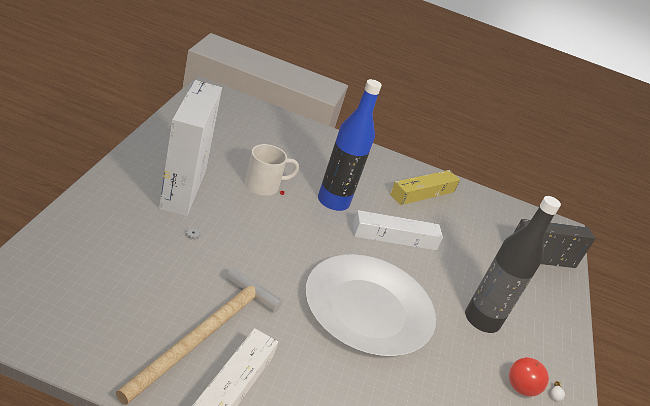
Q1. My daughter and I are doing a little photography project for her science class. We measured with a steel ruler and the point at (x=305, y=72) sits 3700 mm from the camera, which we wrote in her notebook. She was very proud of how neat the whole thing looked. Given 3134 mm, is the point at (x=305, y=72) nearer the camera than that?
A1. no

